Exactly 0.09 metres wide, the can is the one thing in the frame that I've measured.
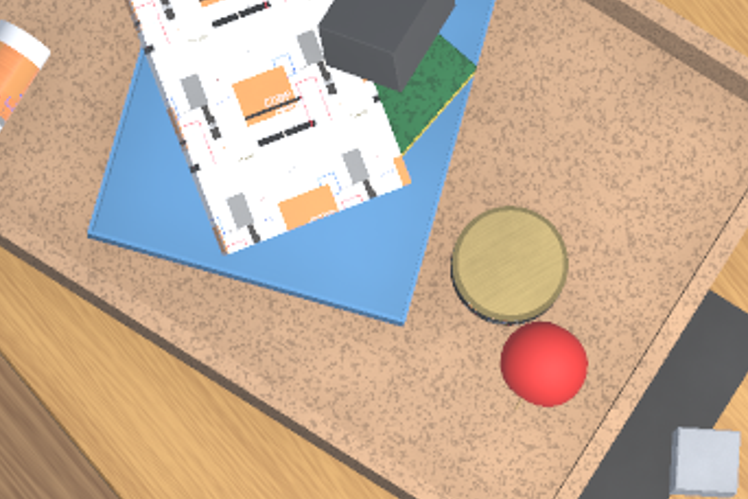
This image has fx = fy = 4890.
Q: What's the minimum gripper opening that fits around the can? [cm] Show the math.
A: True size = 9.0 cm (as stated)
So the width is 9.0 cm.
